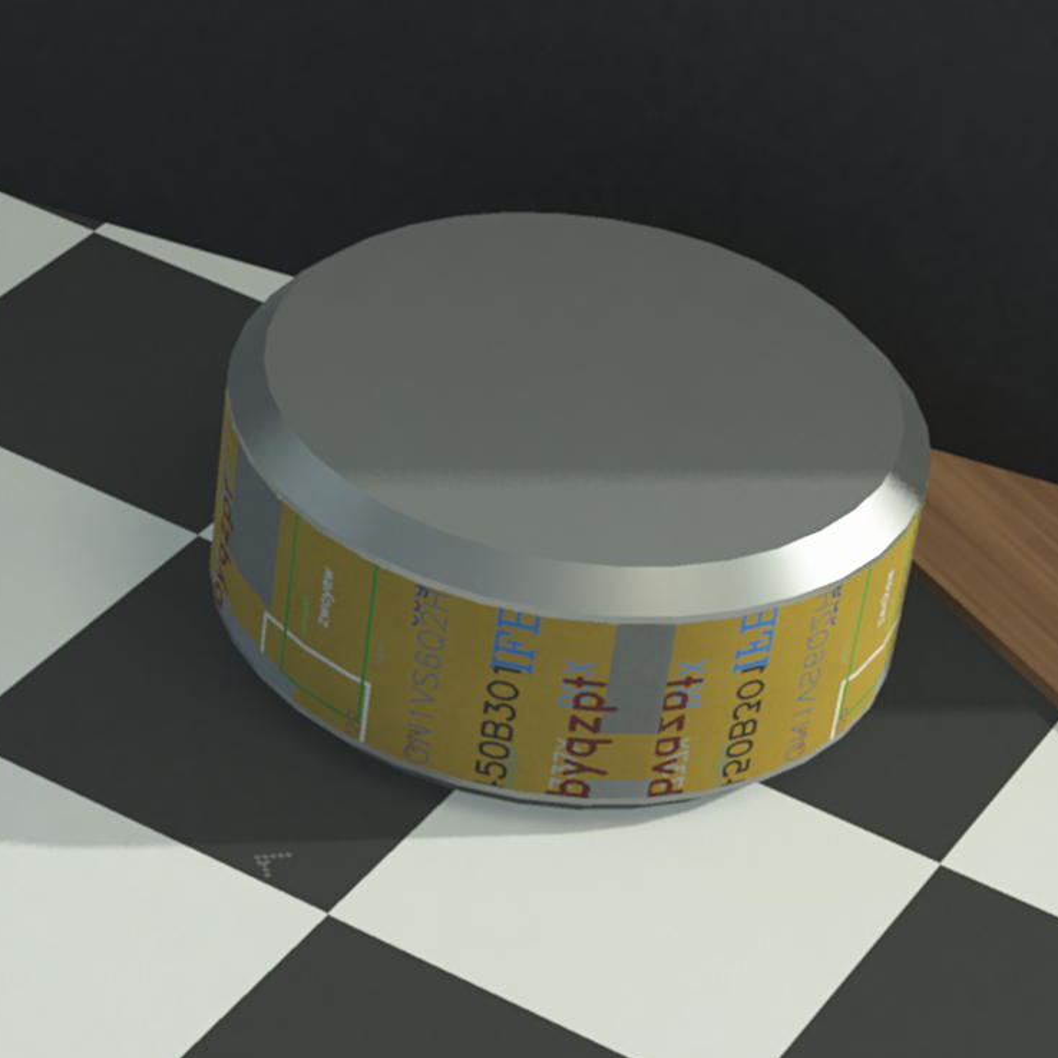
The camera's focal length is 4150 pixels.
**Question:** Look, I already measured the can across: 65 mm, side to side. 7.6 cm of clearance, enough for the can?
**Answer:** yes

